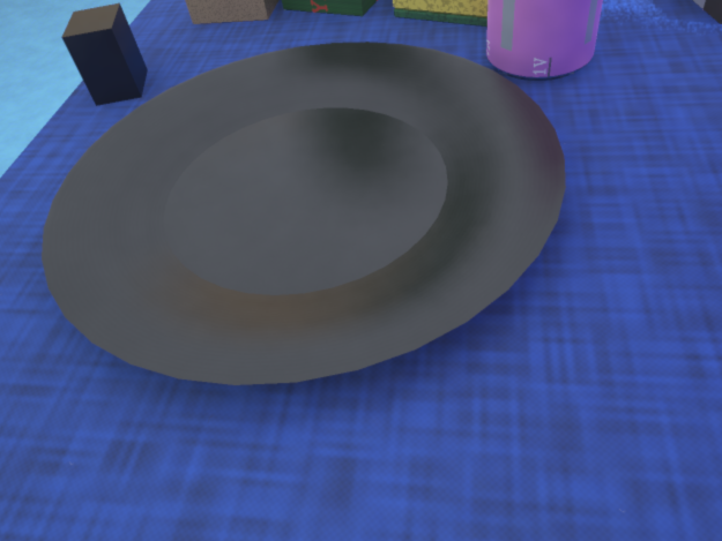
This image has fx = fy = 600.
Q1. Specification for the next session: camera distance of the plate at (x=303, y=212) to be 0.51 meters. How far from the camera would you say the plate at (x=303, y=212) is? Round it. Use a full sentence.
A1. The camera sees the plate at (x=303, y=212) at a depth of 0.3 meters.

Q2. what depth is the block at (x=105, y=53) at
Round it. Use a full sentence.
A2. The block at (x=105, y=53) is at a depth of 0.39 meters.

